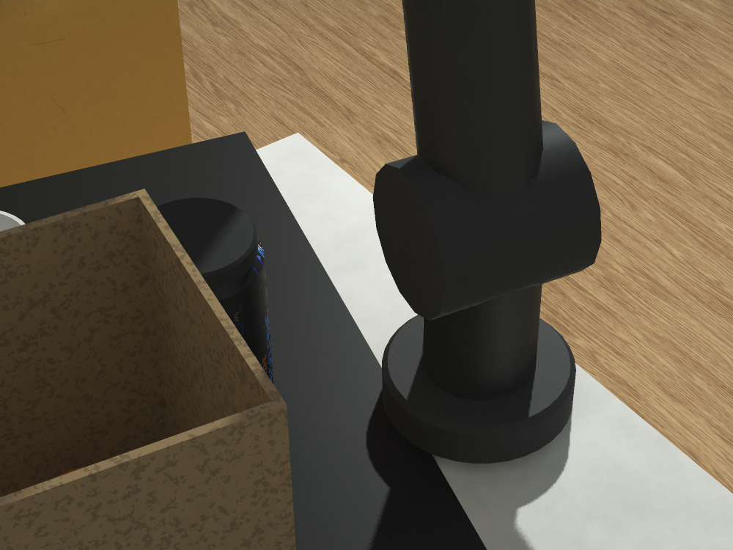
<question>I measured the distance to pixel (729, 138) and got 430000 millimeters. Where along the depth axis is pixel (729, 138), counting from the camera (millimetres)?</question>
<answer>I think there's been a mix-up: it looks like 2762 millimeters, not 430000 millimeters.</answer>
